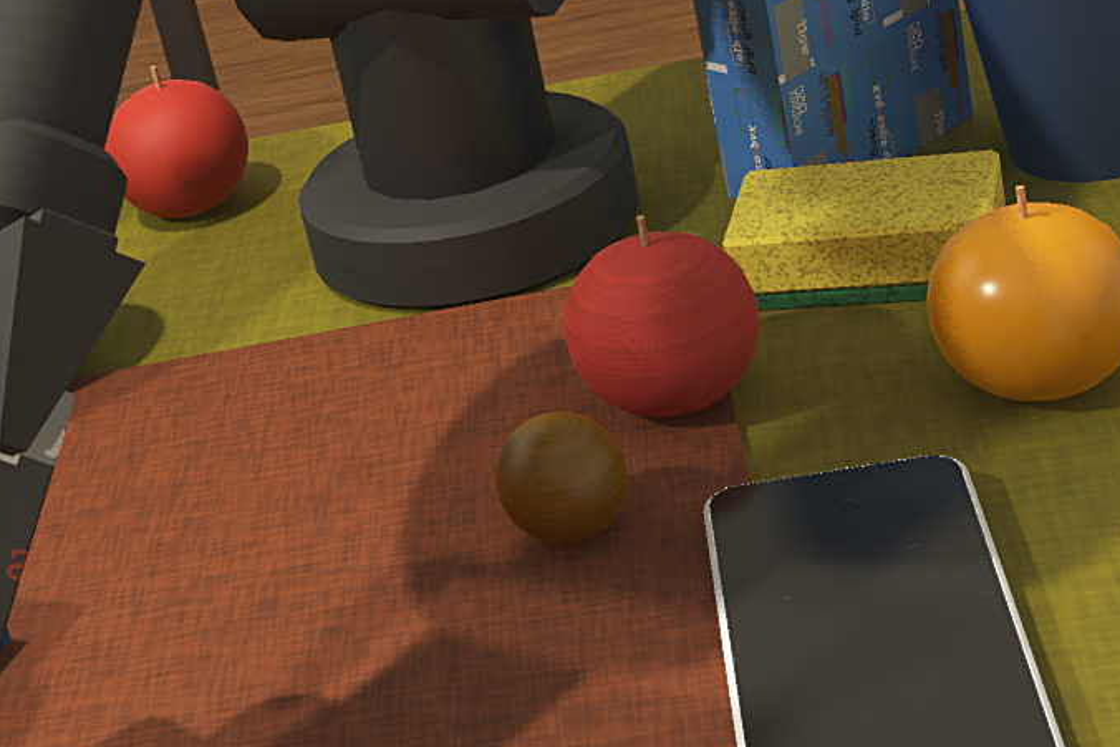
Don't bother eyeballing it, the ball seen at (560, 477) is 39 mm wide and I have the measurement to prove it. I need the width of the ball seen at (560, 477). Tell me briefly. For the ball seen at (560, 477), the width is 39 mm.
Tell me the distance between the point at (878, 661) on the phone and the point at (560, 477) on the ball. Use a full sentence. The straight-line distance between the point at (878, 661) on the phone and the point at (560, 477) on the ball is 115 mm.
